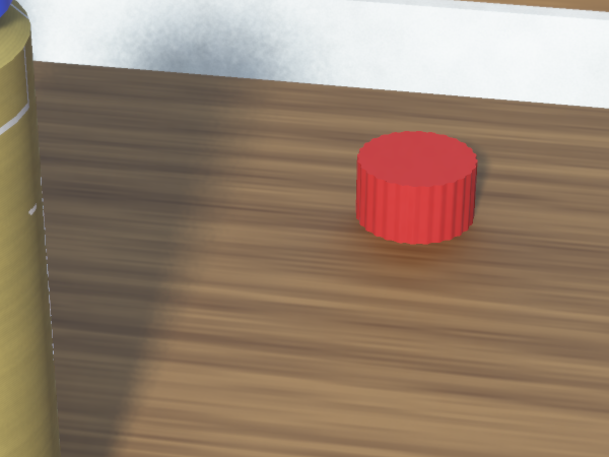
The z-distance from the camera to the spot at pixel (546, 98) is 75.7 cm.
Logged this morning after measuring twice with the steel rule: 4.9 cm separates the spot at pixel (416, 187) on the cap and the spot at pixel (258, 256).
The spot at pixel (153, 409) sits 48.5 cm from the camera.
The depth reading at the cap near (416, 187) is 54.8 cm.
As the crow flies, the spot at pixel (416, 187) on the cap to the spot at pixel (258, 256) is 4.9 cm.
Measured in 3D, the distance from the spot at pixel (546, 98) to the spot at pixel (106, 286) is 31.1 cm.
